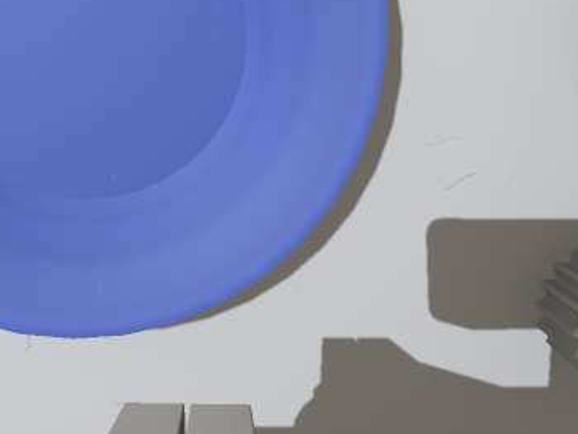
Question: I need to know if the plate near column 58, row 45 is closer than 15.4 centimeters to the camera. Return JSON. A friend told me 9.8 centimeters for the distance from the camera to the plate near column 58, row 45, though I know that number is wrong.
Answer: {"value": false}

